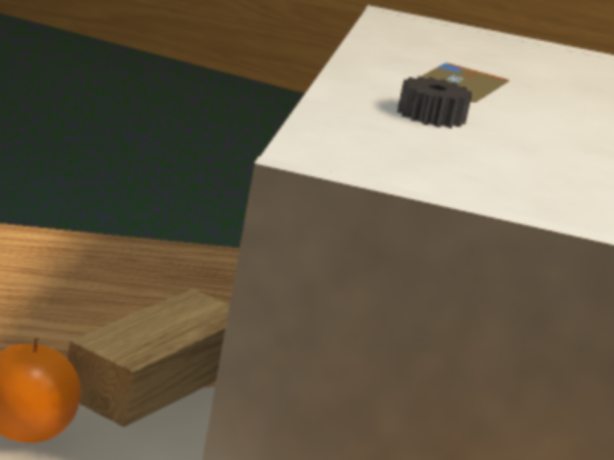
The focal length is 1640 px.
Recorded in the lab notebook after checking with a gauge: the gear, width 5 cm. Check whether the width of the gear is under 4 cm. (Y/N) N
